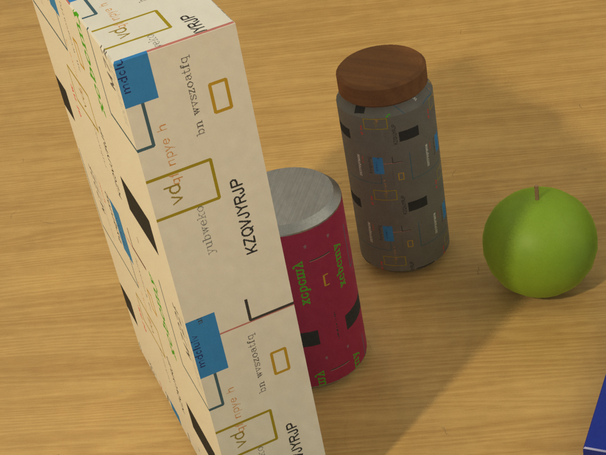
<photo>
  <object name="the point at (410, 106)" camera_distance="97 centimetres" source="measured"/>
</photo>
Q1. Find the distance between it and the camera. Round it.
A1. 97 centimetres.

